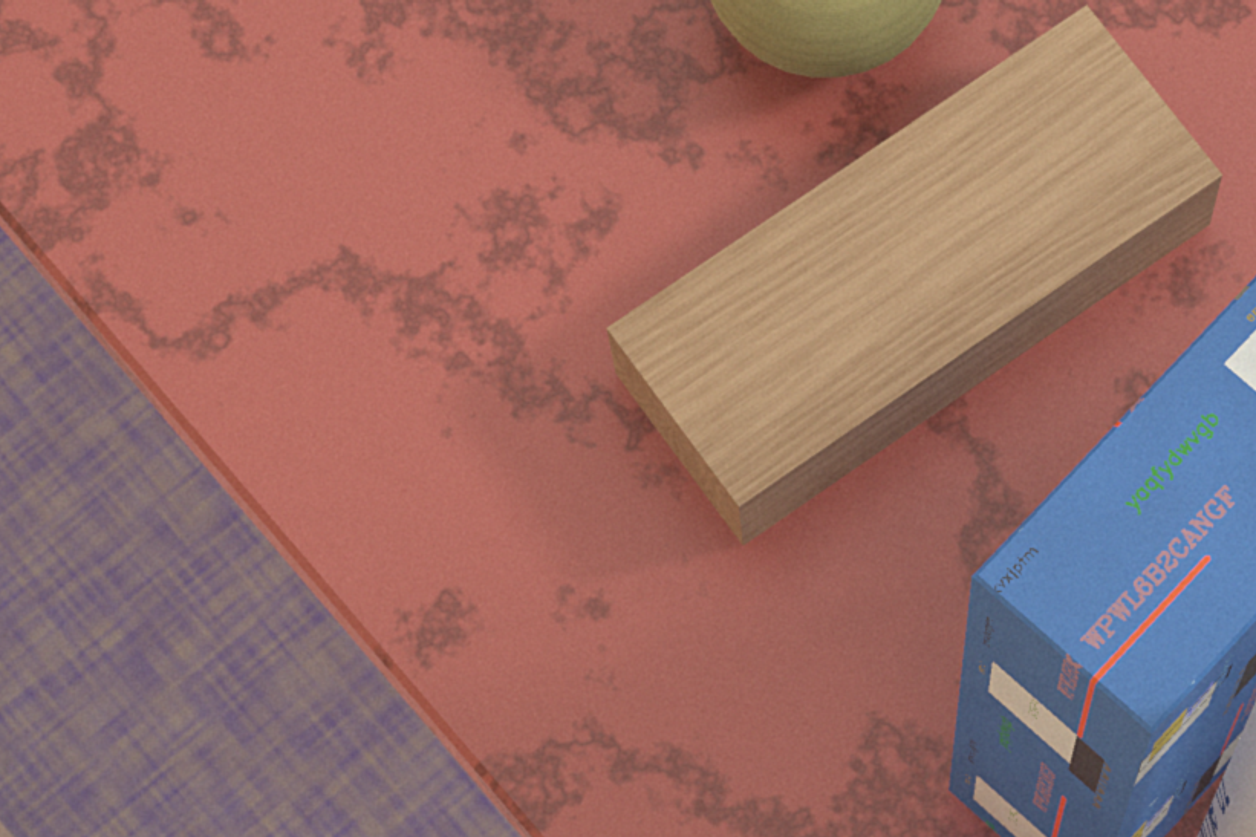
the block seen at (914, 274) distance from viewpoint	82.3 cm
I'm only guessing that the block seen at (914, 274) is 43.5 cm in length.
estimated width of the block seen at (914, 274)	5.6 cm
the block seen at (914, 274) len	13.3 cm
